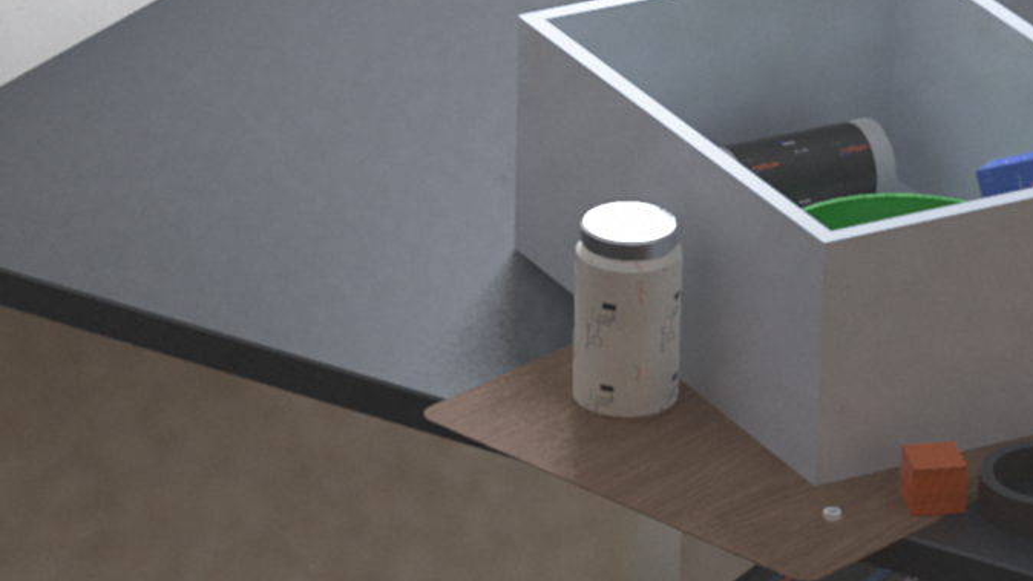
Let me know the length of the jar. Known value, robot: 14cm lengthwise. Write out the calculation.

Real size = 14.0 cm (given)
So the length is 14.0 cm.
